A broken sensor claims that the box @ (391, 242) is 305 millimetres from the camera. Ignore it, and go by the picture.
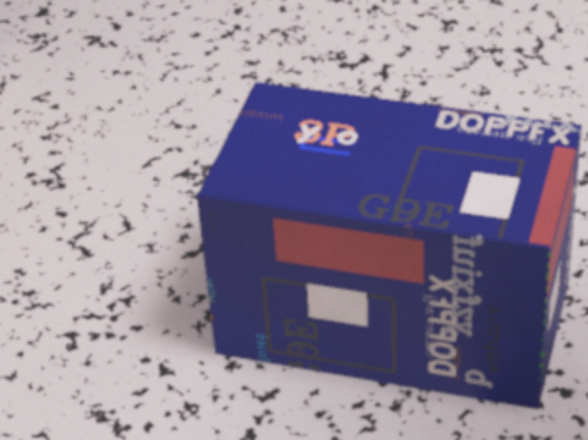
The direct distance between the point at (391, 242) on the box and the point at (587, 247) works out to 123 millimetres.
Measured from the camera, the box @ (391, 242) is 519 millimetres away.
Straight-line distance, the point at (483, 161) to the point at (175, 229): 147 millimetres.
